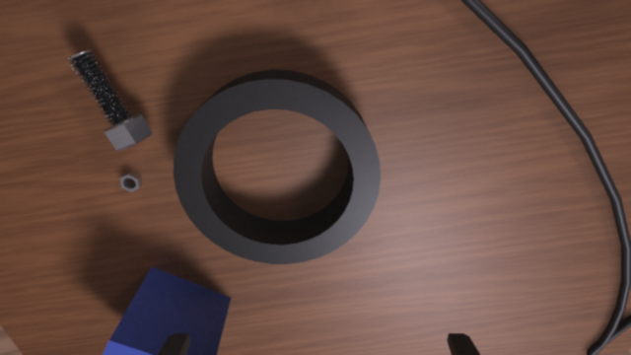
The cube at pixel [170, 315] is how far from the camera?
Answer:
210 mm.
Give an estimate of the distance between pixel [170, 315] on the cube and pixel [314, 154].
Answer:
127 mm.
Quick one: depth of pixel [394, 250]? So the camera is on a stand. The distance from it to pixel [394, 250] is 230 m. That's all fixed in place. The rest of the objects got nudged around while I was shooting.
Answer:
230 m can't be right. It looks like about 230 mm.
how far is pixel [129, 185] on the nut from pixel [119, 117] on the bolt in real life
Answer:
44 mm.
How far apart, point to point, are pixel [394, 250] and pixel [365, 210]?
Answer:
58 mm.
